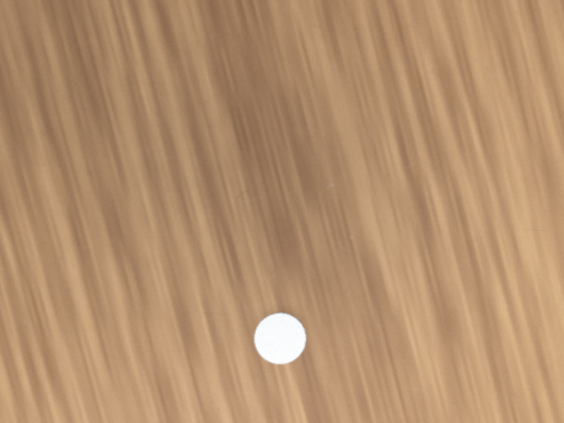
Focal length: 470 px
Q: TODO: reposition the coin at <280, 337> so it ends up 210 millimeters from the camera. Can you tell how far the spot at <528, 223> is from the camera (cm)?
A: 22
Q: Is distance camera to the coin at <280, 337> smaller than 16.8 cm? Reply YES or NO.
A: NO.
